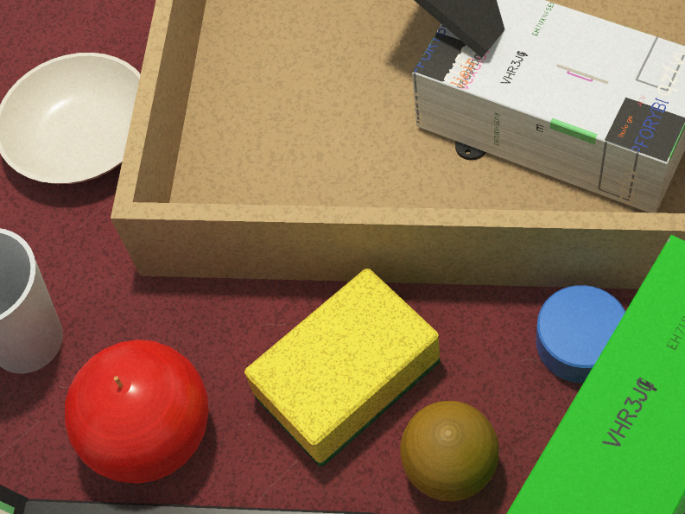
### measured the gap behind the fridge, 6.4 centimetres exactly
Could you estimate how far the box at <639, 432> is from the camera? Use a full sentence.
The box at <639, 432> sits 51.4 centimetres from the camera.

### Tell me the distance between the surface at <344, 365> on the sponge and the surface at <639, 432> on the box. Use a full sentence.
The surface at <344, 365> on the sponge and the surface at <639, 432> on the box are 24.6 centimetres apart.

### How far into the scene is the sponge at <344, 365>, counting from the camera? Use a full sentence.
The camera depth at the sponge at <344, 365> is 72.6 centimetres.

